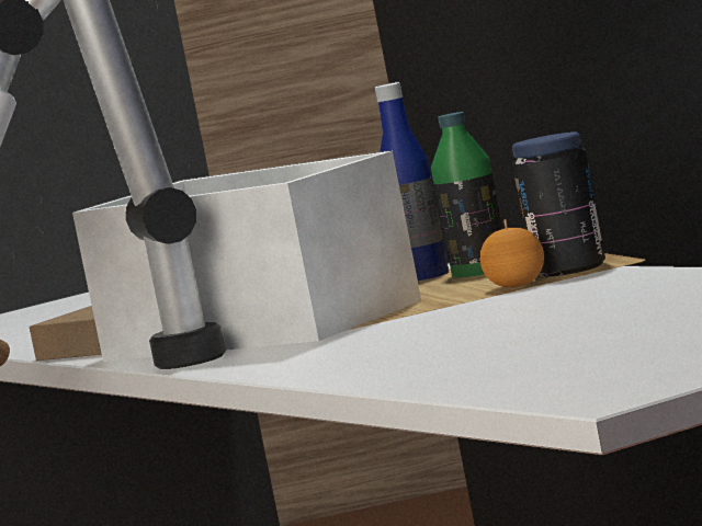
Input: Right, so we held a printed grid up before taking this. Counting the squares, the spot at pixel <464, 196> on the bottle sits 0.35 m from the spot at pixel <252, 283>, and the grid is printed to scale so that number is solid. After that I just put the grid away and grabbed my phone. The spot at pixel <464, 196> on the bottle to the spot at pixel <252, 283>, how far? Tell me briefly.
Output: It comes to 0.35 m.
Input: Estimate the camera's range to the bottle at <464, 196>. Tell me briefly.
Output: That's 3.3 m.
